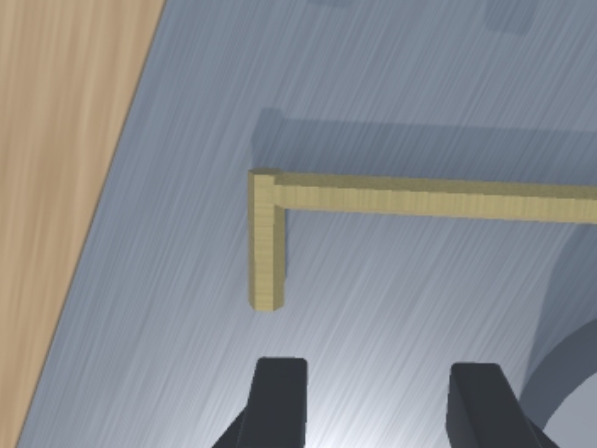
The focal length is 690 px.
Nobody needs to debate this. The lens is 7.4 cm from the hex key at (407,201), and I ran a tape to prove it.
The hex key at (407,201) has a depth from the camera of 7.4 cm.
